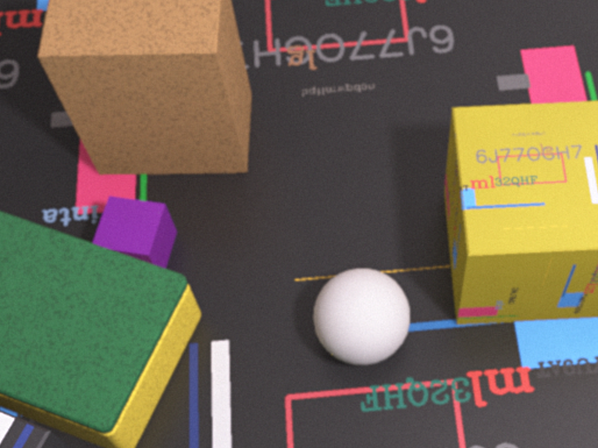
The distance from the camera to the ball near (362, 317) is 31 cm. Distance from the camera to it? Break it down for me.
Depth = 31.0 cm (as stated)
Answer: 31.0 cm
